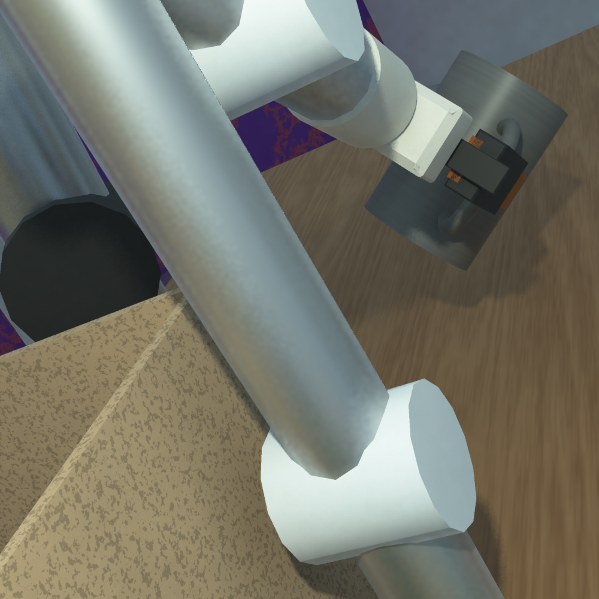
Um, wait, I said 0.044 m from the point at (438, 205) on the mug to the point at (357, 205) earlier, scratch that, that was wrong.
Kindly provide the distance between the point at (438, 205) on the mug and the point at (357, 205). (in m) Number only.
0.524

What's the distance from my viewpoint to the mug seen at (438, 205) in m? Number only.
0.605

